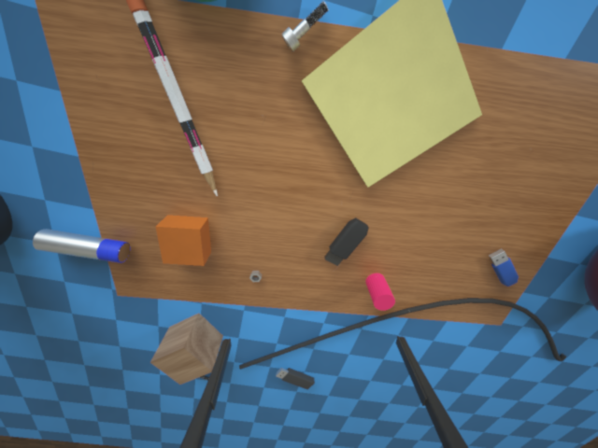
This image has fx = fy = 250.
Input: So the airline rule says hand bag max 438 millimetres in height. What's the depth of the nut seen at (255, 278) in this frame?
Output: About 241 millimetres from the camera.
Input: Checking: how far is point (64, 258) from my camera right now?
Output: That's 231 millimetres.
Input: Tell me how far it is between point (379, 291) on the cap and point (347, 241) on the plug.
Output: I get 55 millimetres.
